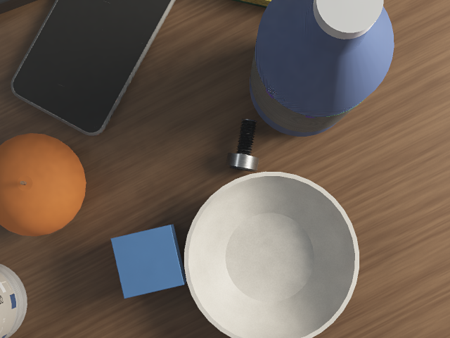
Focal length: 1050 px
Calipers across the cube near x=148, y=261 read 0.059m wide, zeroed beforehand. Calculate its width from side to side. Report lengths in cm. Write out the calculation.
Physical size ≈ 5.9 cm (given)
Answer: 5.9 cm
